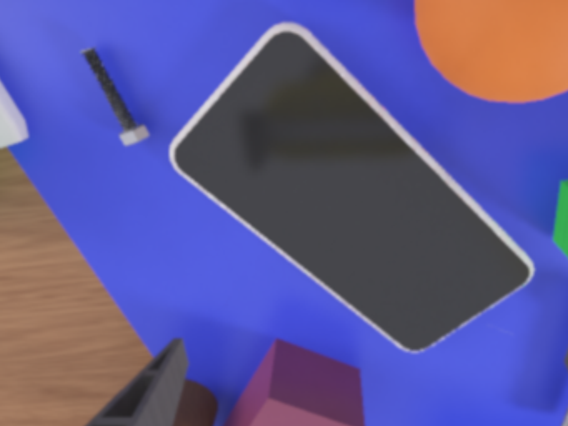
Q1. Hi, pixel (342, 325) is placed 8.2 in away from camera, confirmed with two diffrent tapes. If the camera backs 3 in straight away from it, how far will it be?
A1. 11.2 in

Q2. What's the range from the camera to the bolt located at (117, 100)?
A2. 6.2 in

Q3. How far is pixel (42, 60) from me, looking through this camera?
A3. 6.3 in

